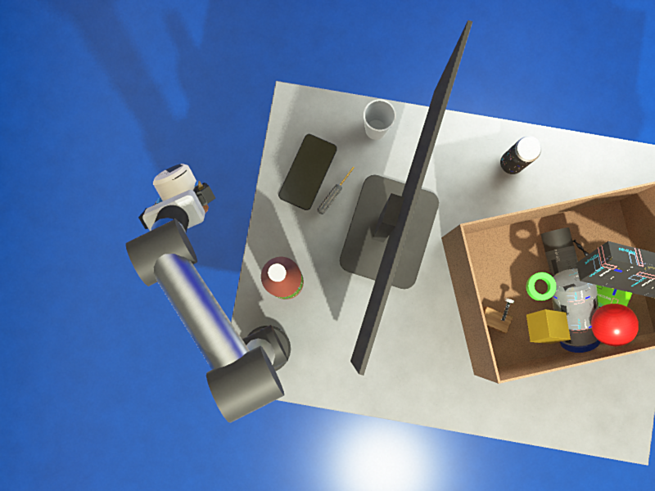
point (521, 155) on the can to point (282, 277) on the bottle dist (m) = 0.56
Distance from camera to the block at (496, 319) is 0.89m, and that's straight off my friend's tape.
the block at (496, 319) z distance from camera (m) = 0.89
